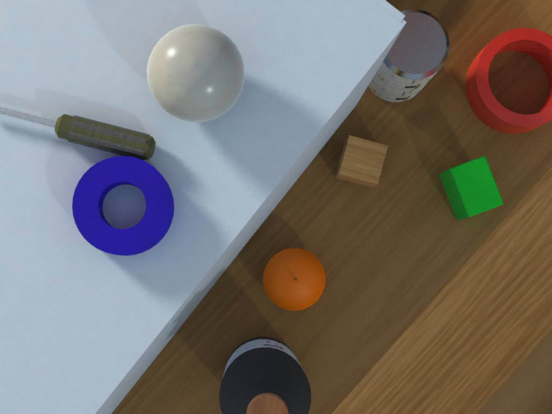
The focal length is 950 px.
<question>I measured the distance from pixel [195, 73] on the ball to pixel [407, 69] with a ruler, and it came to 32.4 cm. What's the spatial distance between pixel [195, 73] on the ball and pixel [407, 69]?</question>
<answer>32.4 cm</answer>
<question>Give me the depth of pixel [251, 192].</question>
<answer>about 65.7 cm</answer>
